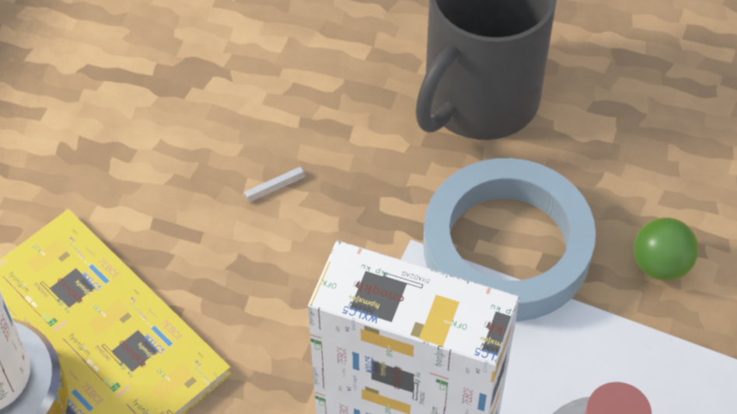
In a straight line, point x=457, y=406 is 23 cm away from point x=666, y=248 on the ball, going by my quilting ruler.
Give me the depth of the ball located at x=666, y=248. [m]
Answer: Depth: 0.883 m.
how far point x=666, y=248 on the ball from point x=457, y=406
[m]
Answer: It comes to 0.23 m.
